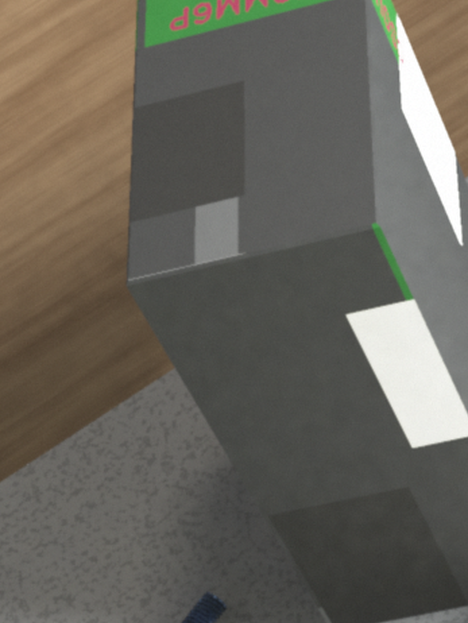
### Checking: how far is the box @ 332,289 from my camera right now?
58.9 cm.

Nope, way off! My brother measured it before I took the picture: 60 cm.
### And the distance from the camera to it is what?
60 cm.

